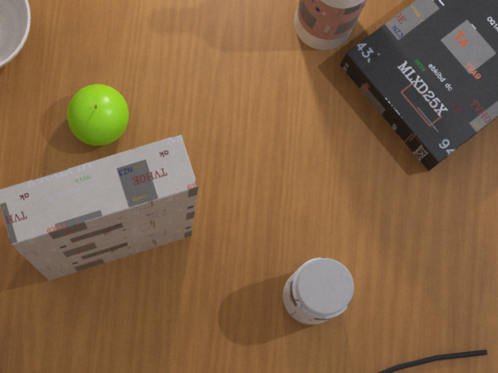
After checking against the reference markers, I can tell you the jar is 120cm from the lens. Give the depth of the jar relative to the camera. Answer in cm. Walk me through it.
Distance from the camera ≈ 120.0 cm (given)
So the depth is 120.0 cm.
